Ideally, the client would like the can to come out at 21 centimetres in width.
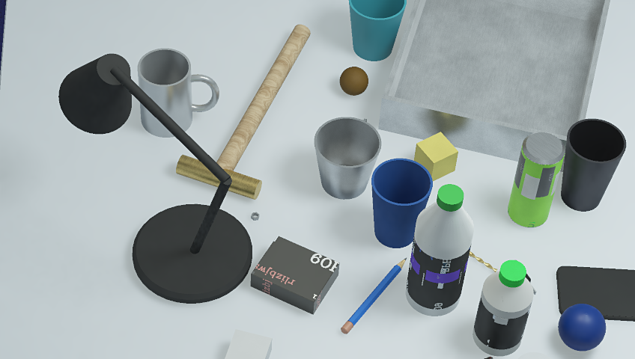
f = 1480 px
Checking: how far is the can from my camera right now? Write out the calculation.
Actual span ≈ 5.2 cm
Edges: (515, 174), (556, 184)
Span in pixels = √((556 − 515)² + (184 − 174)²) = 42 px
Depth = focal length × actual span ÷ span in pixels = 1480 × 5.2 ÷ 42 = 183.2 cm
